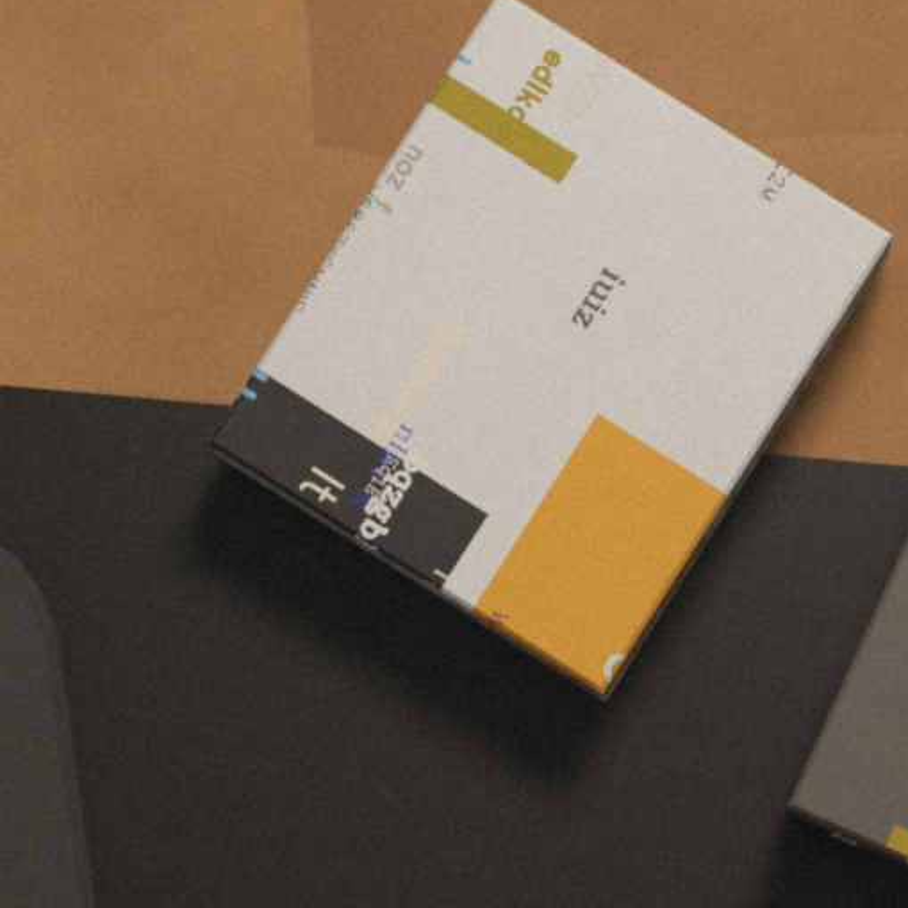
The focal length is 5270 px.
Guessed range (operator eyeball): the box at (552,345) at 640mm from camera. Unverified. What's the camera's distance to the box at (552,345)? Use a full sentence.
The z-distance from the camera to the box at (552,345) is 847mm.

